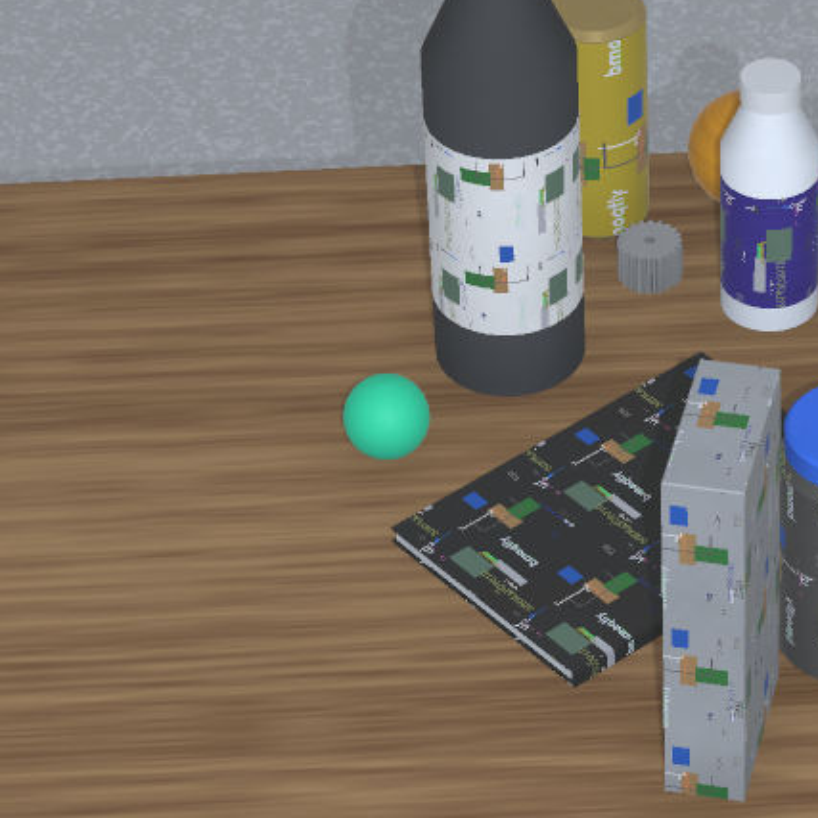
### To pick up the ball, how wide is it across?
0.04 m.

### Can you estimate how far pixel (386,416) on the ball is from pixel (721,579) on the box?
0.3 m.

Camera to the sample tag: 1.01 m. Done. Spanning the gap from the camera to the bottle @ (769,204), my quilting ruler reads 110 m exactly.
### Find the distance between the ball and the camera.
2.38 m.

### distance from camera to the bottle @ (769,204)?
110 m can't be right. It looks like about 2.43 m.

